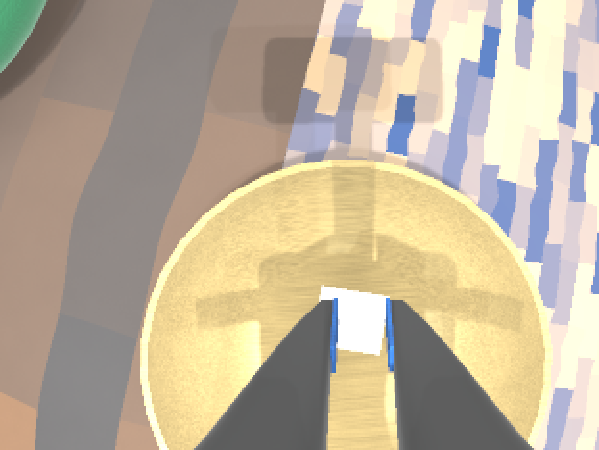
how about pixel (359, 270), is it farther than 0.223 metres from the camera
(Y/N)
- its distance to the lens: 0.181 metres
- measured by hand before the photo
N

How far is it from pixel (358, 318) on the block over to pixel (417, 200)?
I get 0.04 metres.

